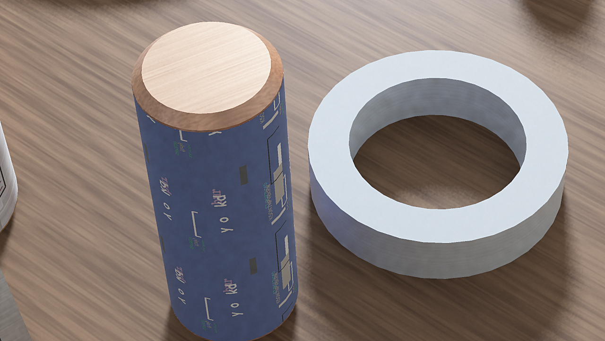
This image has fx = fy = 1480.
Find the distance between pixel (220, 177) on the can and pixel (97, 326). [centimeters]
12.2 cm

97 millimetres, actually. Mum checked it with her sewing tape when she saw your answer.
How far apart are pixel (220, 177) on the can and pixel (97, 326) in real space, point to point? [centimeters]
9.7 cm

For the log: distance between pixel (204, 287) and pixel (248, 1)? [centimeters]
16.7 cm

